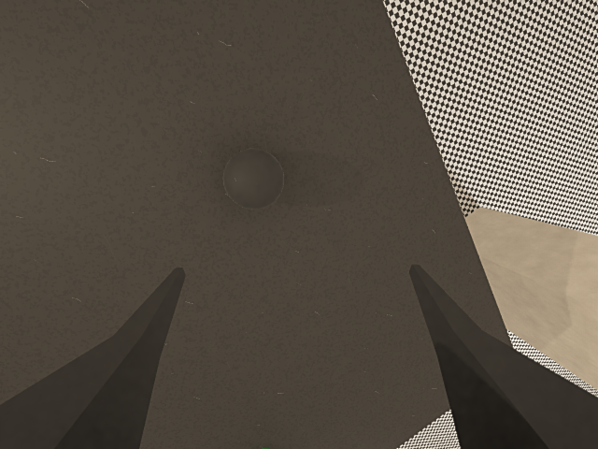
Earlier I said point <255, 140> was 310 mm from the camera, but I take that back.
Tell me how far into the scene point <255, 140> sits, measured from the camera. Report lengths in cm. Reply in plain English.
Depth: 31.3 centimetres.
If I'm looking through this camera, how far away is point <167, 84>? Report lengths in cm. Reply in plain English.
The camera is 27.8 centimetres from point <167, 84>.
